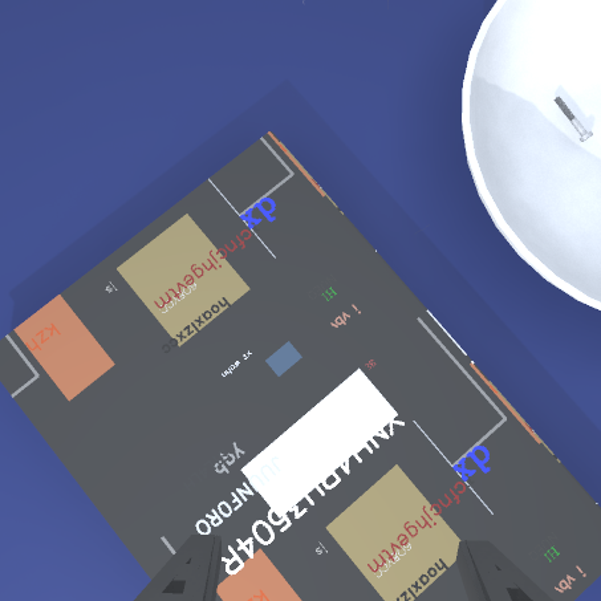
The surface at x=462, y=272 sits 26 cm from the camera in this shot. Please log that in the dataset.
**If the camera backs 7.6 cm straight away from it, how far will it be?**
33.6 cm

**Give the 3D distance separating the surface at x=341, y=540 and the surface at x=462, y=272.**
around 12.9 cm

